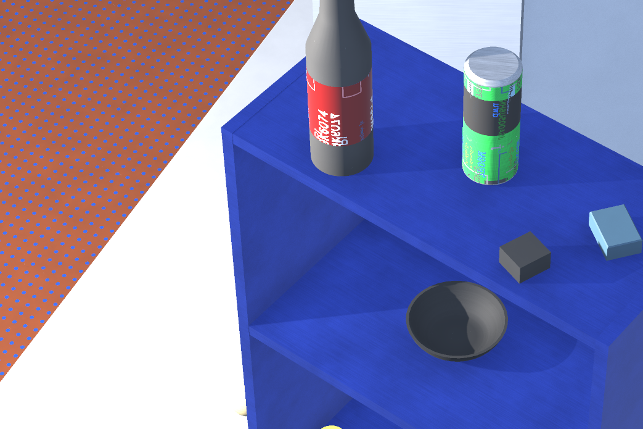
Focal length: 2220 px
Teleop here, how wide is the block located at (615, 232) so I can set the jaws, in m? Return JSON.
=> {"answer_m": 0.04}
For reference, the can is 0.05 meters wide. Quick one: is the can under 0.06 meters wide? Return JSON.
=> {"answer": true}
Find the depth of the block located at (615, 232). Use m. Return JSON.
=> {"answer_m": 1.95}
